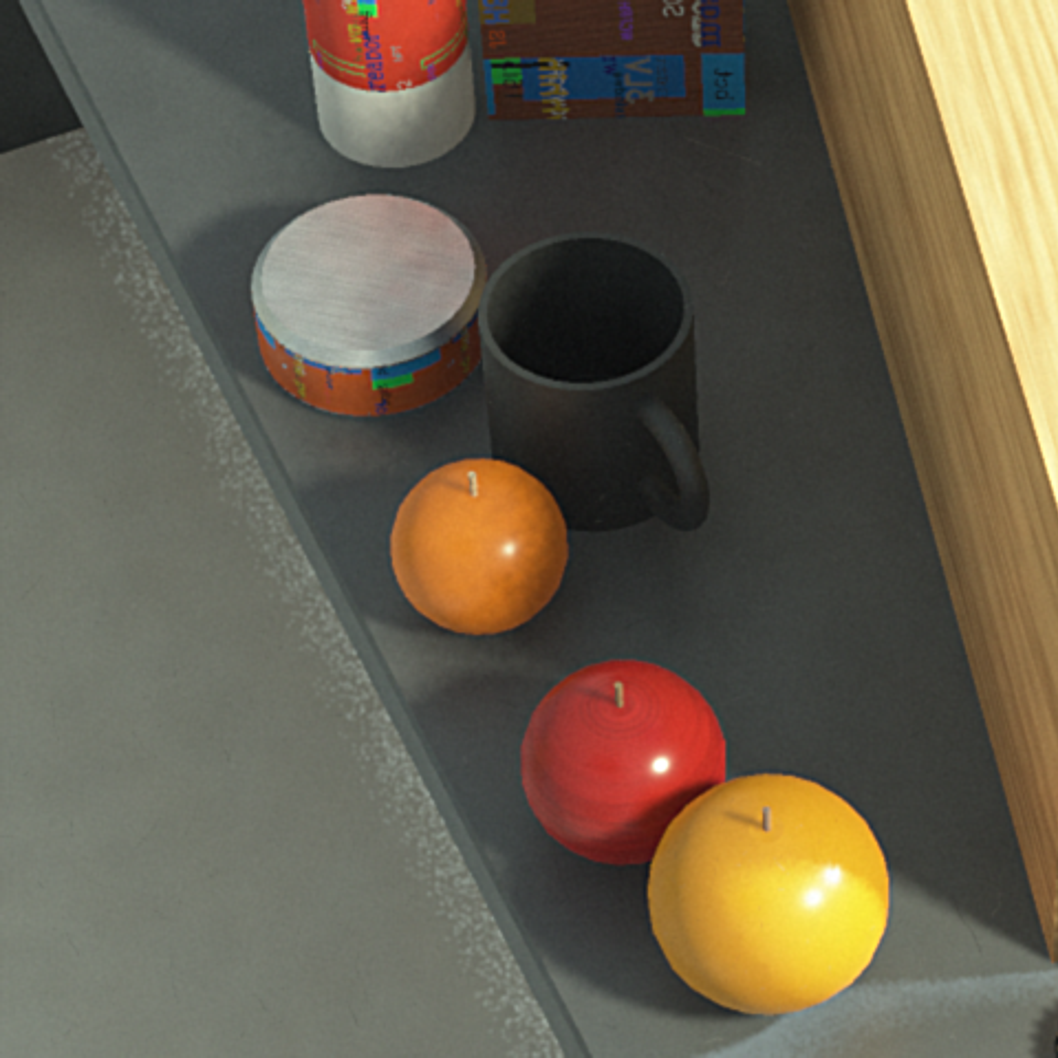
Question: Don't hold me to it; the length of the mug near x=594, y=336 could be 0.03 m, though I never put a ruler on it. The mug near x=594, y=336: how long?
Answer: It's 0.11 m long.

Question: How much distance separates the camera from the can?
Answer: It's about 1.63 m away.

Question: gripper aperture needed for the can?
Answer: 0.08 m, roughly.

